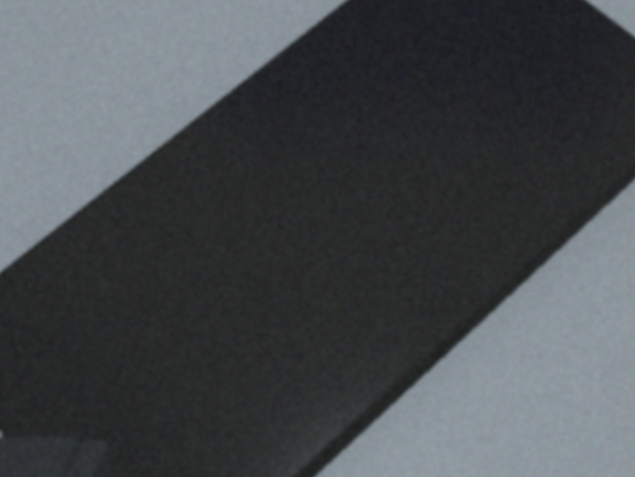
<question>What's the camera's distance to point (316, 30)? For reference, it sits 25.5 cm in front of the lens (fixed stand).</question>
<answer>25.5 cm</answer>
